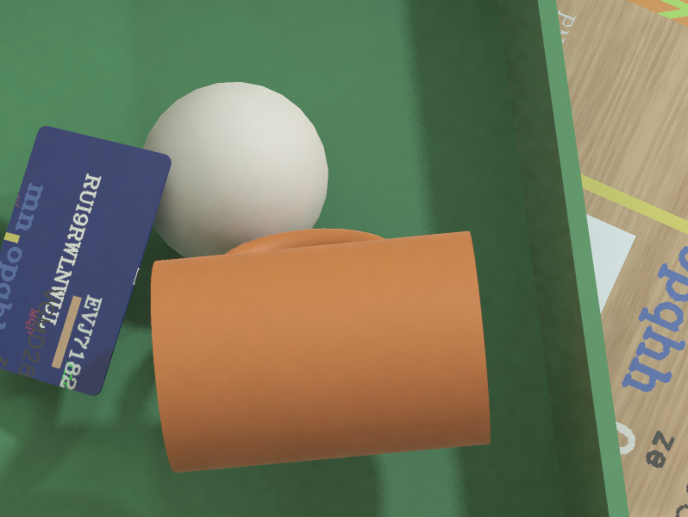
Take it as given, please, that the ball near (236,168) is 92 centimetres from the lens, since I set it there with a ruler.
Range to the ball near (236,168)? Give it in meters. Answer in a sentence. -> The camera is separated from the ball near (236,168) by 0.92 m.
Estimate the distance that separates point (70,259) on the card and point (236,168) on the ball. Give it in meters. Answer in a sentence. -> The vector from point (70,259) on the card to point (236,168) on the ball has a length of 0.084 m.
